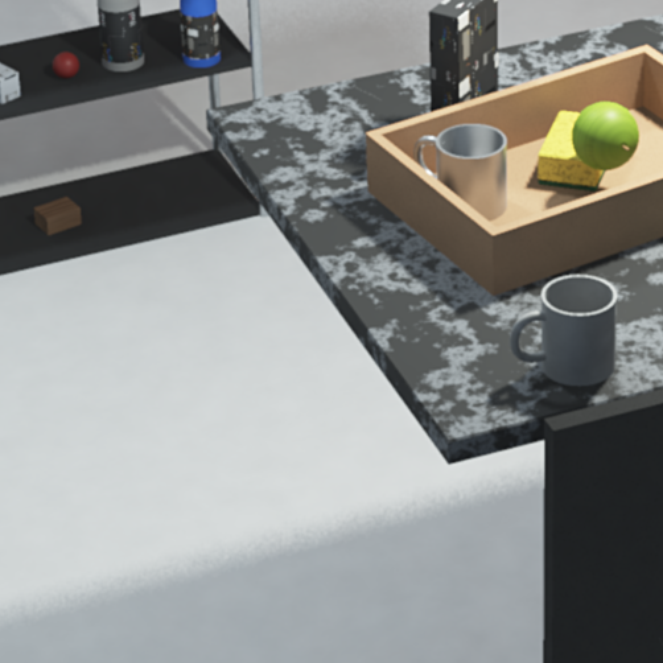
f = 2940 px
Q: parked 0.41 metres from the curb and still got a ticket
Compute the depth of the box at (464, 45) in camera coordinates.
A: 3.28 metres
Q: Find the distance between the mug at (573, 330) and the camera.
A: 2.92 metres
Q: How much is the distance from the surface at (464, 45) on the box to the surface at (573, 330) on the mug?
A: 0.49 metres
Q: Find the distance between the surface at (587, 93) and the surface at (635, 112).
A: 0.08 metres
